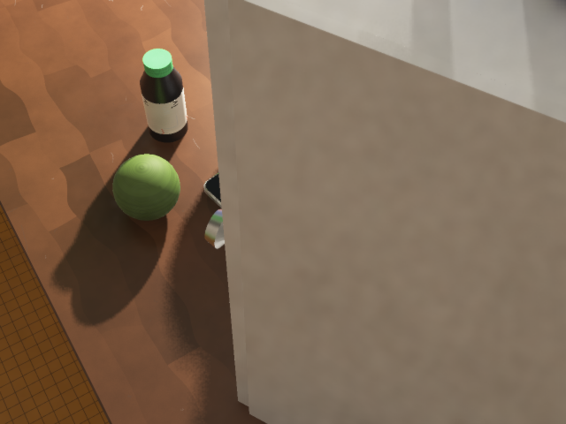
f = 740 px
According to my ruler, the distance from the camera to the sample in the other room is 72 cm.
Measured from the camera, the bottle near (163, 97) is 79.5 cm away.
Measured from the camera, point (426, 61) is 26.8 cm away.
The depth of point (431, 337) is 40.8 cm.
